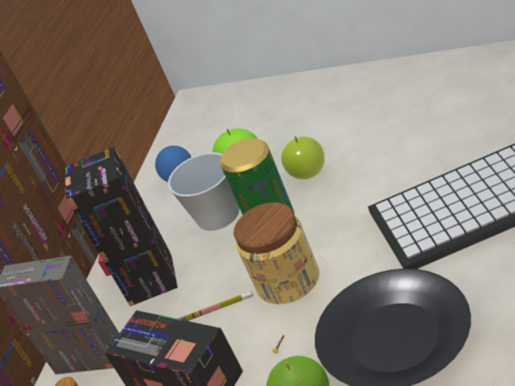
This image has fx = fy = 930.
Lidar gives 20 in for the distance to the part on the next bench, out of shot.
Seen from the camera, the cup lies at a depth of 49 in.
